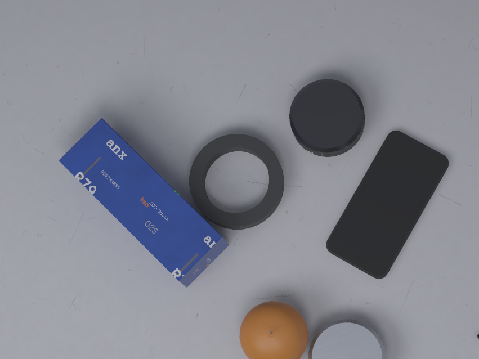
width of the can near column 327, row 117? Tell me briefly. Close to 0.08 m.
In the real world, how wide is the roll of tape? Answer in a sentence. My estimate is 0.11 m.
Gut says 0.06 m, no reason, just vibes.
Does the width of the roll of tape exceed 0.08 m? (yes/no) Yes.
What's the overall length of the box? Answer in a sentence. It comes to about 0.2 m.
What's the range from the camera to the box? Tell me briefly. 1.73 m from the camera.
